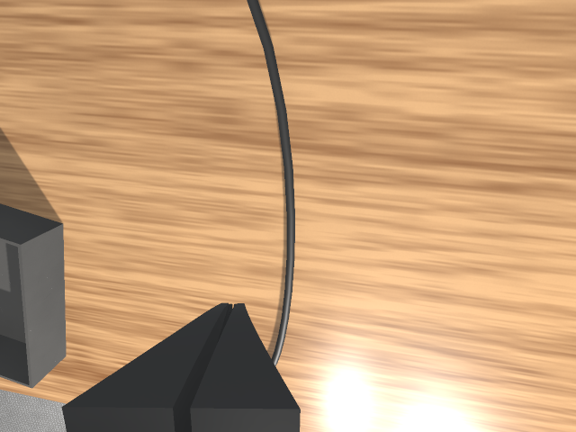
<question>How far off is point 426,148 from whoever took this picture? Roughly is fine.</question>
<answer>Roughly 0.19 meters.</answer>
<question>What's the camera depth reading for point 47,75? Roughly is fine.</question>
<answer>About 0.21 meters.</answer>
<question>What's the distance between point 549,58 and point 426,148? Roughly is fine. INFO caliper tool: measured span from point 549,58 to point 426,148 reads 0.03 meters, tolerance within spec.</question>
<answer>I get 0.03 meters.</answer>
